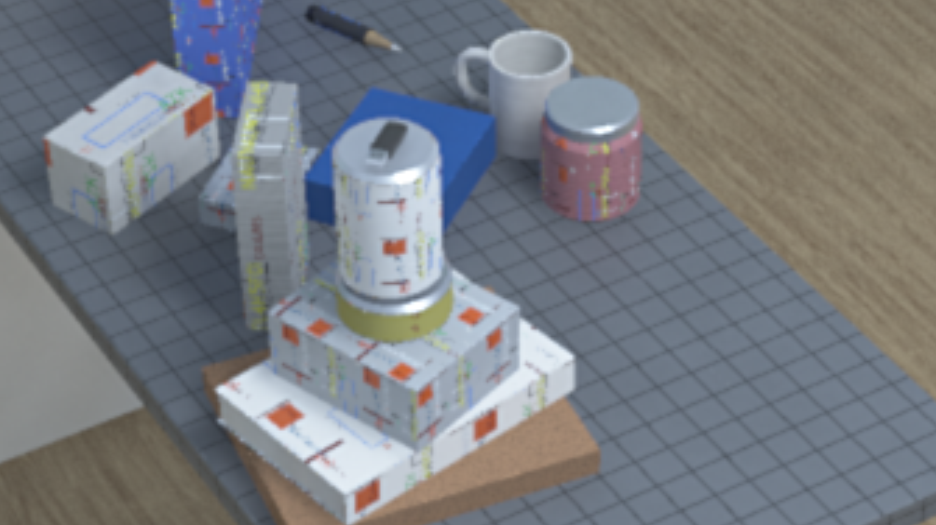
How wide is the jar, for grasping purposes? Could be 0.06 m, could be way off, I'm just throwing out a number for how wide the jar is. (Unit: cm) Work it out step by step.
Depth ≈ 235.5 cm
Edge pixels: (543, 149), (641, 149)
Span in pixels = 641 − 543 = 98 px
Focal length ≈ 2940 px
Actual span = depth × span in pixels / focal length = 235.5 × 98 / 2940 = 7.8 cm
